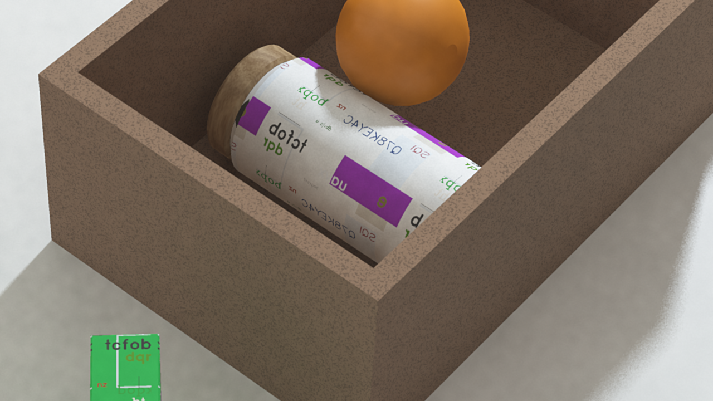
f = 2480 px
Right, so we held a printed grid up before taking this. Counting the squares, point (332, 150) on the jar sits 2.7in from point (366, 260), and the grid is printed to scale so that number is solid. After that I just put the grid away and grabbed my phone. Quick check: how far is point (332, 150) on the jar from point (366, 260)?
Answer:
2.7in
